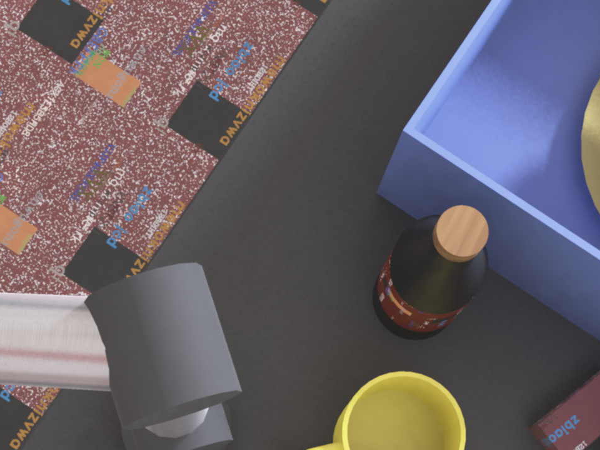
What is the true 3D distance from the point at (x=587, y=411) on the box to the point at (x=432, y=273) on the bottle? 0.198 m
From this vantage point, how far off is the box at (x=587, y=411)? 1.17 m
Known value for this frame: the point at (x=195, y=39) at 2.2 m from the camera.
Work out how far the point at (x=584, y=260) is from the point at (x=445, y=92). 0.159 m
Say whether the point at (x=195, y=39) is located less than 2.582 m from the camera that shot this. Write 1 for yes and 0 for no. 1
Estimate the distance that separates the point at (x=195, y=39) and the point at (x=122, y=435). 1.124 m
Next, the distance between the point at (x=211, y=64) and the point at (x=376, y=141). 0.995 m
